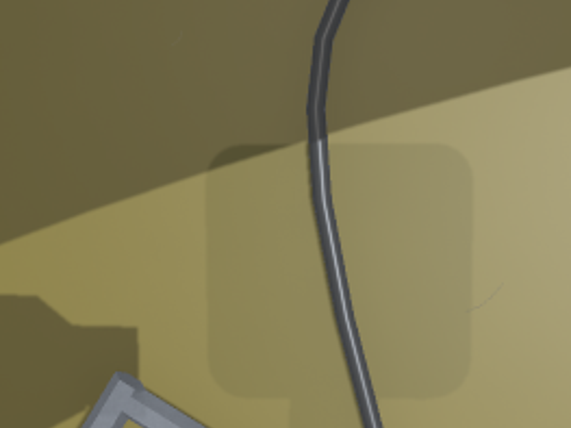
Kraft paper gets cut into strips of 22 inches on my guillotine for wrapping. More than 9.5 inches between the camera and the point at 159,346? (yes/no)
yes
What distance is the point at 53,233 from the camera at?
Measured from the camera, the point at 53,233 is 11.2 inches away.
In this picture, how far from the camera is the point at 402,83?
The z-distance from the camera to the point at 402,83 is 10.8 inches.
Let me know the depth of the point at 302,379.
The camera sees the point at 302,379 at a depth of 11.1 inches.
